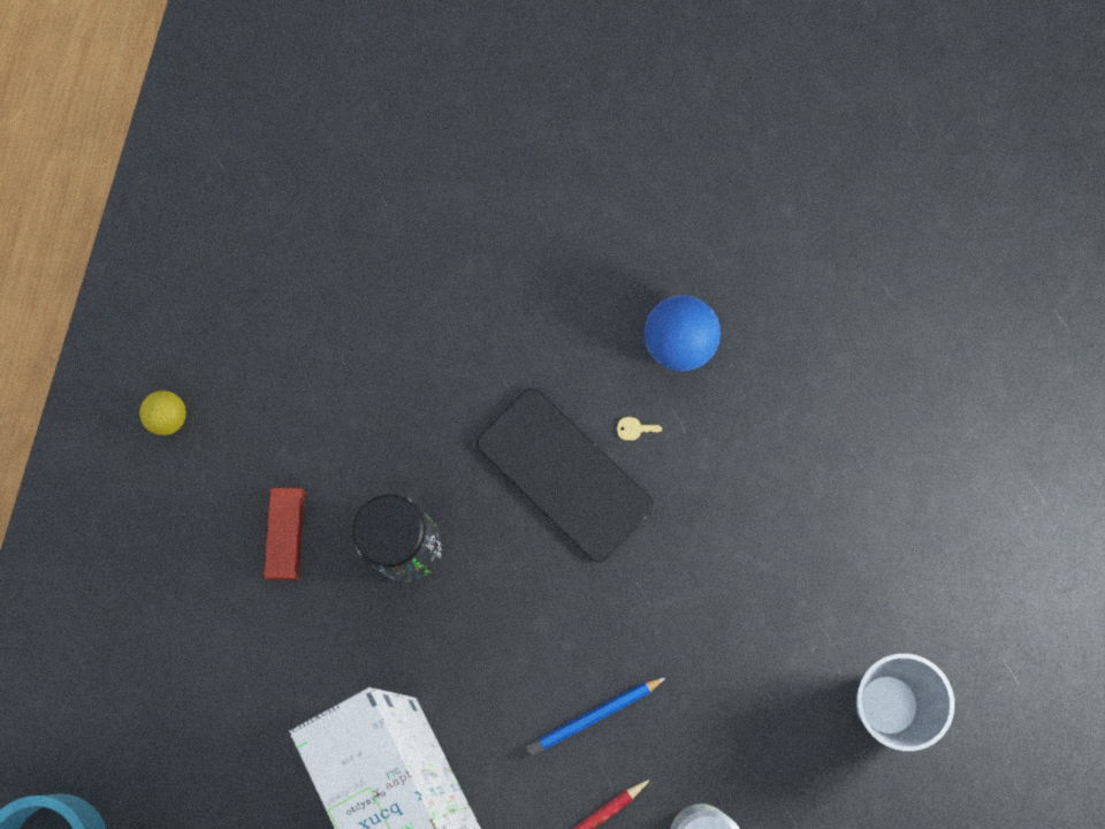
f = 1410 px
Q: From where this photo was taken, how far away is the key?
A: about 1254 mm
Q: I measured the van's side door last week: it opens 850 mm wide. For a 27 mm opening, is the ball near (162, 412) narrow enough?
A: nope
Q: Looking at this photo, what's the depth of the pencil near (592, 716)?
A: about 1192 mm
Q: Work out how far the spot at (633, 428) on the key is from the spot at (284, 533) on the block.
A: about 321 mm
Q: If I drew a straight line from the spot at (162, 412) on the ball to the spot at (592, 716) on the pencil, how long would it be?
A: about 461 mm
